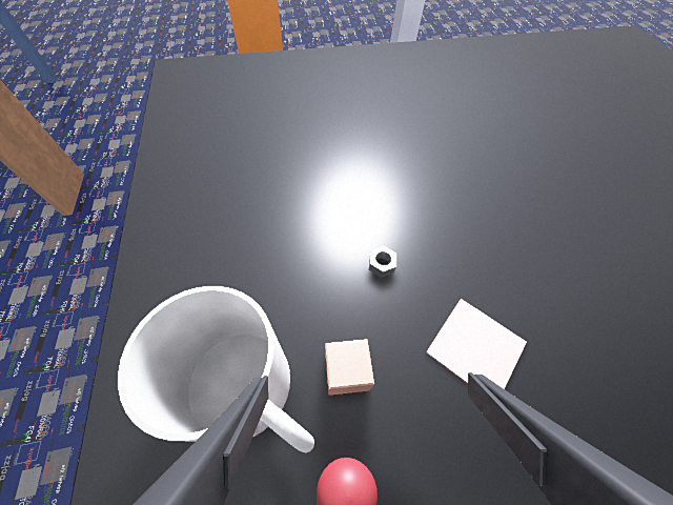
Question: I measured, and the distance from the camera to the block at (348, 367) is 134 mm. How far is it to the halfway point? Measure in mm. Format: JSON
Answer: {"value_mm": 67}

